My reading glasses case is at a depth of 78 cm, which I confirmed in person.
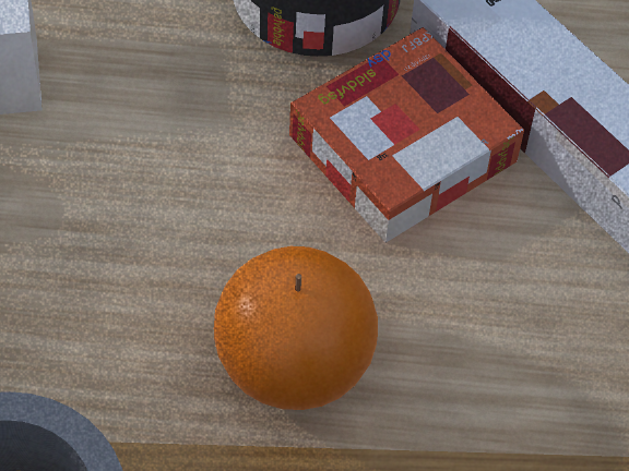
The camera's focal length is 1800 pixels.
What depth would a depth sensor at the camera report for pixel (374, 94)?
Approximately 85.3 cm
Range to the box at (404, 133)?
Approximately 84.1 cm
